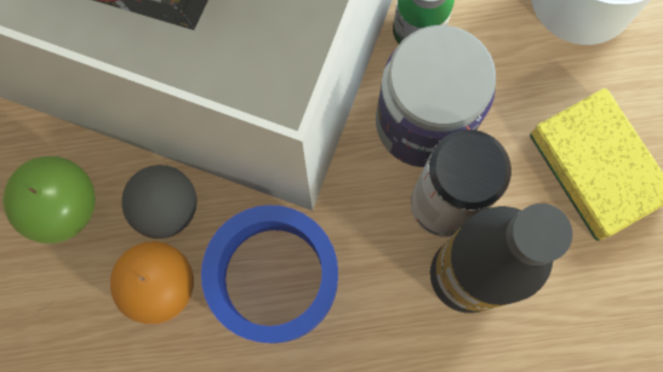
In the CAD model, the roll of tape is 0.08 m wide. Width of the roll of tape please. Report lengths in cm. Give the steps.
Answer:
Actual span = 8.0 cm (given)
There's nothing to calculate: the width is 8.0 cm.
